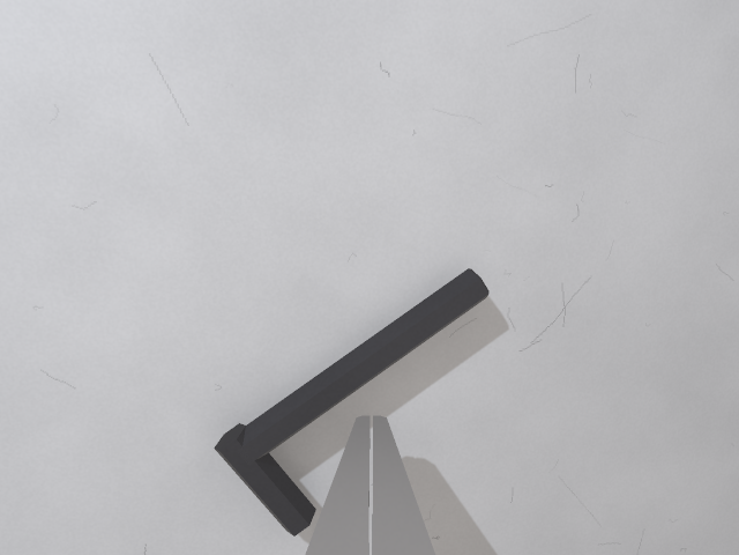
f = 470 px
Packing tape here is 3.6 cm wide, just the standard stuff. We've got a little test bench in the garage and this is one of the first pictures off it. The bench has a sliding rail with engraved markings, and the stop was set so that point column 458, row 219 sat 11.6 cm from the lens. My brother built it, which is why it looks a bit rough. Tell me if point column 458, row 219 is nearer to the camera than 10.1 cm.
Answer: No.
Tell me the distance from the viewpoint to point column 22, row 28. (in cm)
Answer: 9.3 cm.
